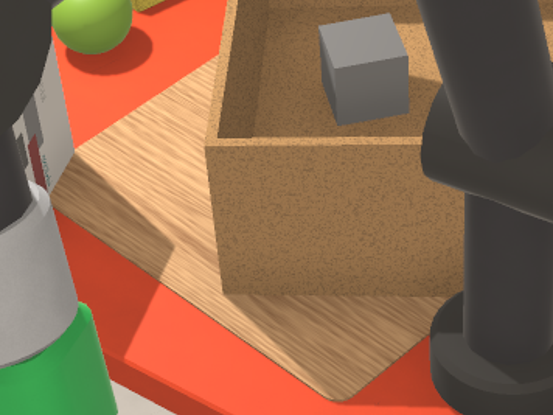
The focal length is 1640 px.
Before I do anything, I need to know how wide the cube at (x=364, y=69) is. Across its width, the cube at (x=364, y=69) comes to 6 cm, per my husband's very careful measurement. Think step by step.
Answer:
Real size ≈ 6.0 cm (from the question)
Answer: 6.0 cm
